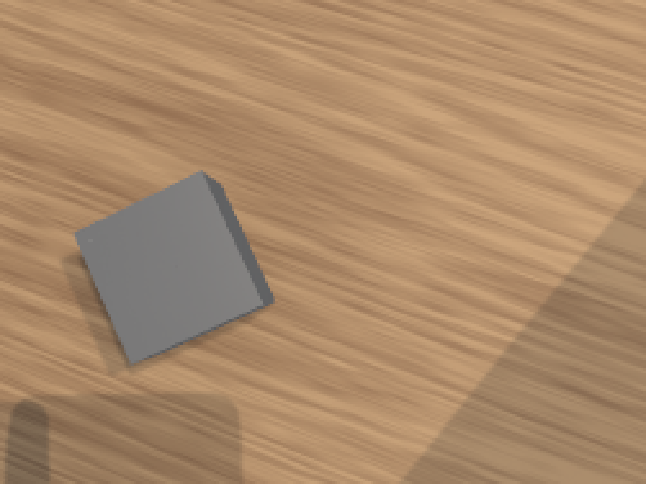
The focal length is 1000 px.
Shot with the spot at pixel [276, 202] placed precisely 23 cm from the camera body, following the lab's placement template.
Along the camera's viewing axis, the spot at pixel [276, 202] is 23 cm out.
